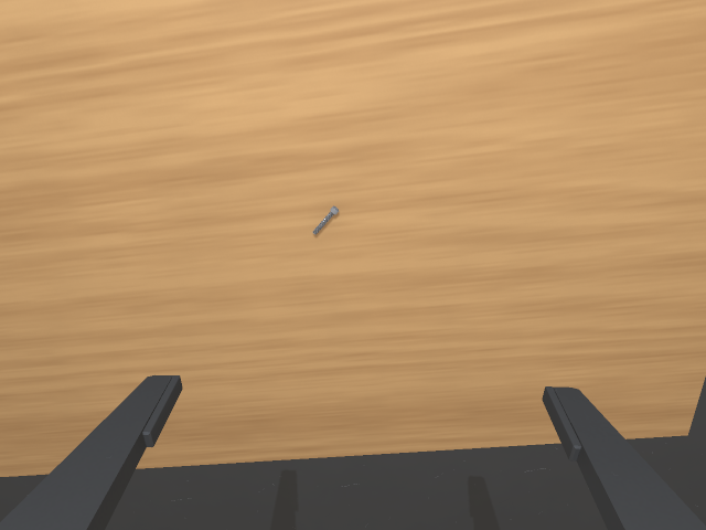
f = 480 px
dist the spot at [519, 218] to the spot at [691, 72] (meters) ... 0.107
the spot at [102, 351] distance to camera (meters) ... 0.343
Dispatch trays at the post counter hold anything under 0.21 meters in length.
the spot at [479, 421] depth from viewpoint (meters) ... 0.364
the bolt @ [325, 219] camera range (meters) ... 0.281
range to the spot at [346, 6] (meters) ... 0.229
